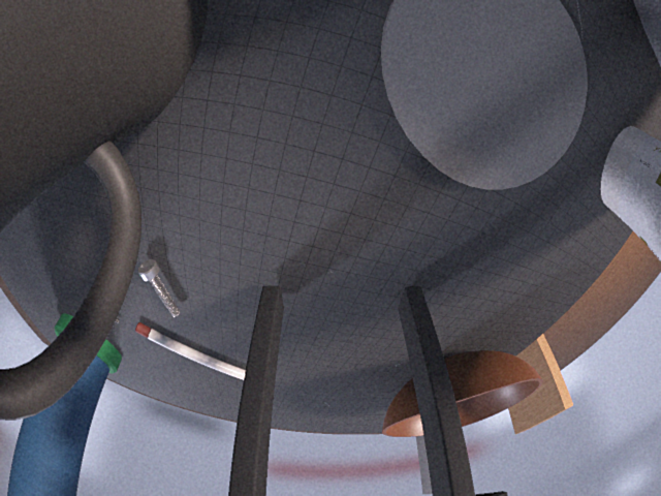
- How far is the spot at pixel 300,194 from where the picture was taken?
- 3.6 in
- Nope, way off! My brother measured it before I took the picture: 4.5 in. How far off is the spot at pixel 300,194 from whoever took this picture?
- 4.5 in
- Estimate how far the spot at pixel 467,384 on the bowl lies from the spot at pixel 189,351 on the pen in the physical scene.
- 9.4 in
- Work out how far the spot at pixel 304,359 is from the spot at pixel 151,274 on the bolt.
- 5.7 in
